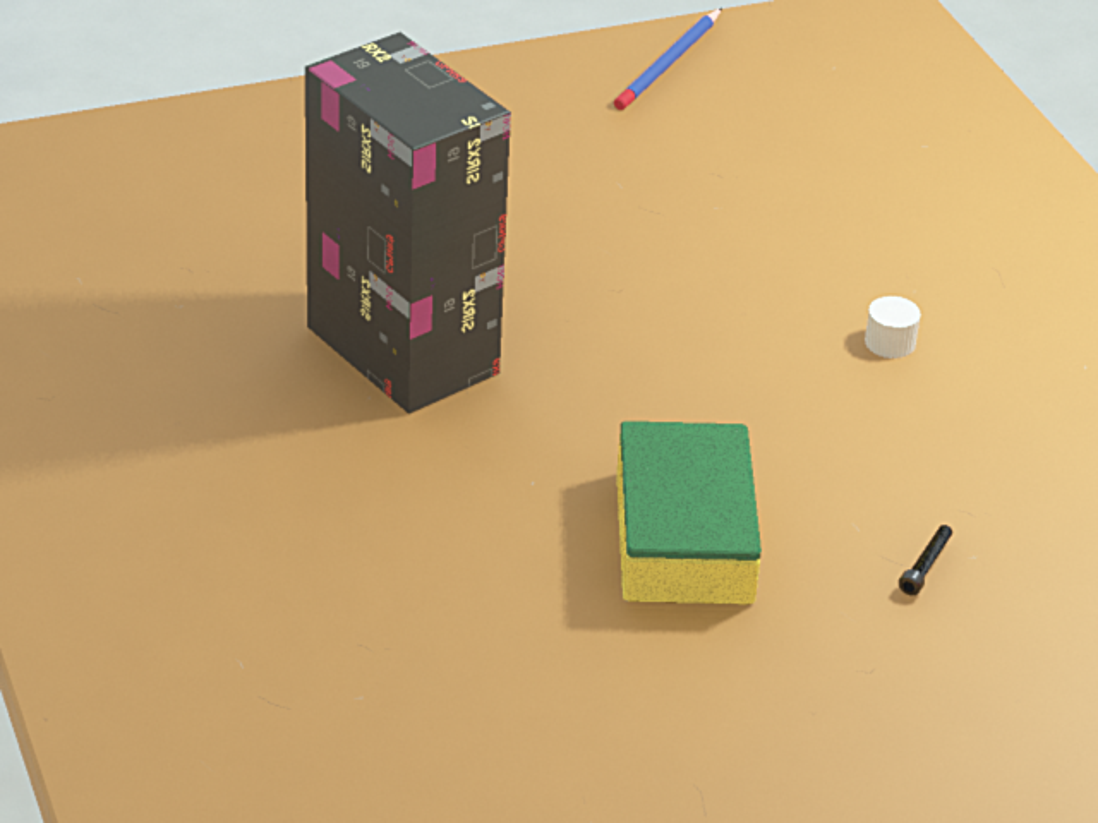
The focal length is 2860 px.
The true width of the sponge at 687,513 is 0.07 m.
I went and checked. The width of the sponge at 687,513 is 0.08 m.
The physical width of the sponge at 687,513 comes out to 0.08 m.
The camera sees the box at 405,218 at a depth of 1.72 m.
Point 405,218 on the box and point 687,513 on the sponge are 0.25 m apart.
